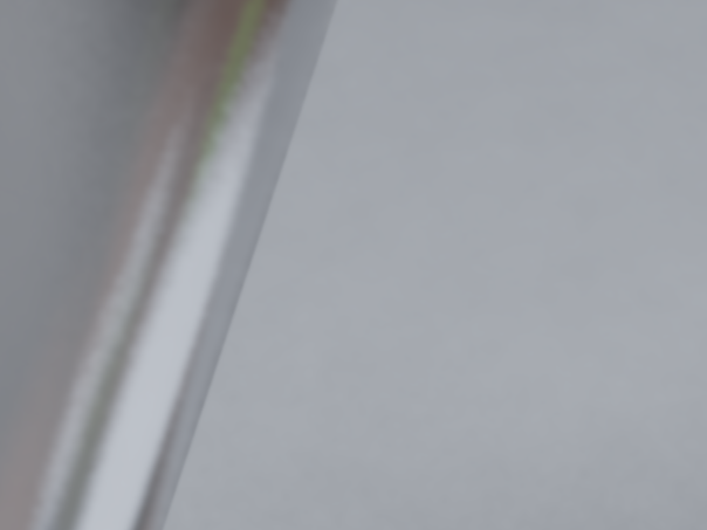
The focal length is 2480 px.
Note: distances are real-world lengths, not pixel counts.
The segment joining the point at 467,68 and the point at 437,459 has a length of 0.431 meters.
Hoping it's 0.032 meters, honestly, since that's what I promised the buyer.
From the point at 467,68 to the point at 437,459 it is 0.431 meters.
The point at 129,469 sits 0.398 meters from the camera.
